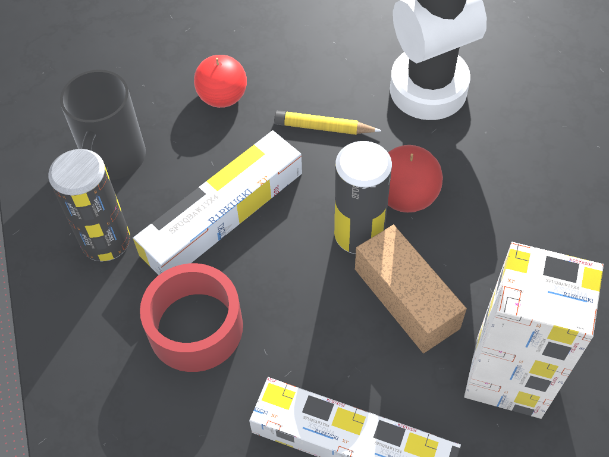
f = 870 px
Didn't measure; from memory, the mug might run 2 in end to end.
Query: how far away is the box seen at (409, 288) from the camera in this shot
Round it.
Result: The camera is 33 in from the box seen at (409, 288).
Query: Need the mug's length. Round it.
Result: 5 in end to end.
